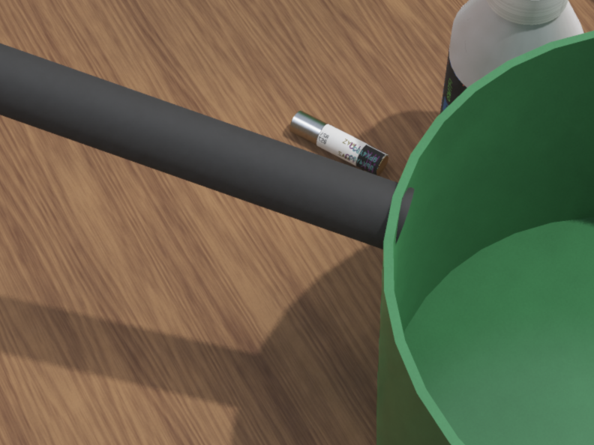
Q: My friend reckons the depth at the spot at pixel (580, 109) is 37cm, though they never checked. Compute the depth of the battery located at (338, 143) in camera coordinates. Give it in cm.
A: Around 55.3 centimetres.
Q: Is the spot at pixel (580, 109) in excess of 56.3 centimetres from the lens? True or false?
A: False.
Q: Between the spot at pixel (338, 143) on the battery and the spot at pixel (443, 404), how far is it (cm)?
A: Around 12.5 centimetres.
